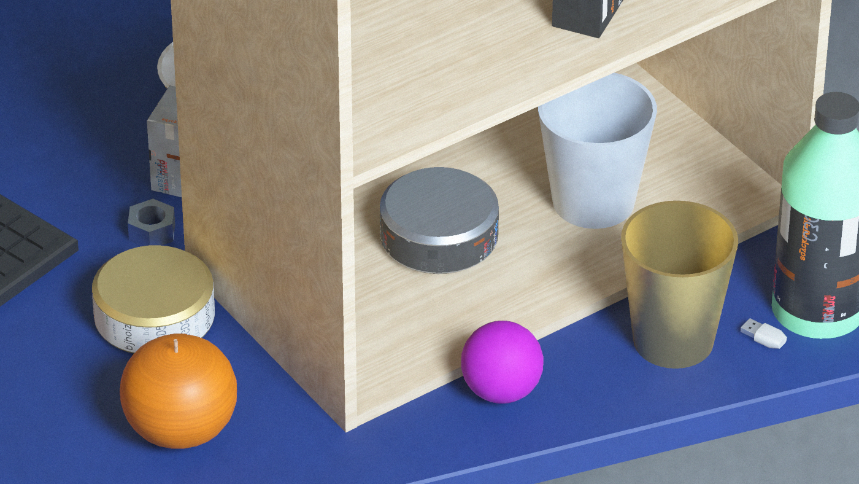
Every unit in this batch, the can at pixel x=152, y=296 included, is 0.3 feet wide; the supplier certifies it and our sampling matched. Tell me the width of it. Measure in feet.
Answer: 0.3
